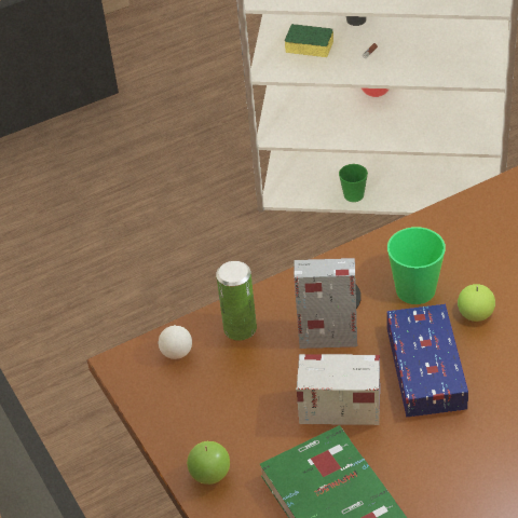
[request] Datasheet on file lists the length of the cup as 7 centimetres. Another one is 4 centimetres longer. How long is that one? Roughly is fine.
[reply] 11 centimetres
